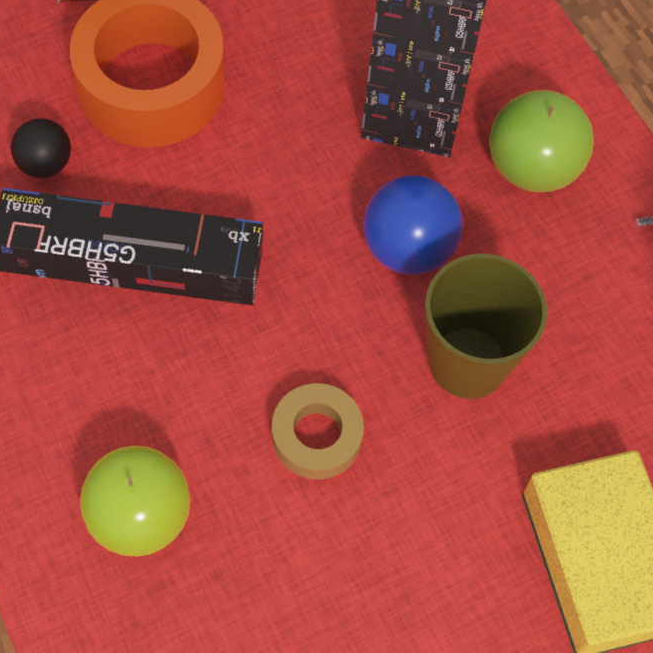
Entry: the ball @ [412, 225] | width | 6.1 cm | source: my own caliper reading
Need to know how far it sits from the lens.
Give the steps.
Actual span = 6.1 cm (given)
Edges: (363, 225), (462, 225)
Apparent span = 462 − 363 = 99 px
Focal length ≈ 1390 px
Depth = focal length × actual span / apparent span = 1390 × 6.1 / 99 = 85.6 cm
